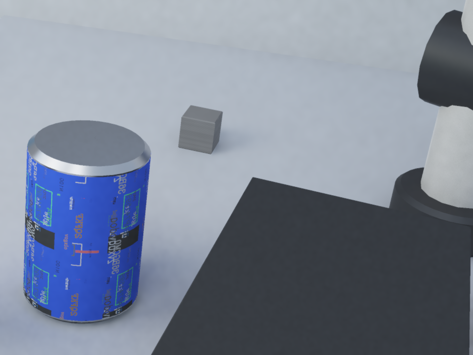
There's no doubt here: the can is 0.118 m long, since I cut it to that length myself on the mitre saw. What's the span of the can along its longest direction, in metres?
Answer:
0.118 m.
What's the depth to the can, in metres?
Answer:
0.474 m.
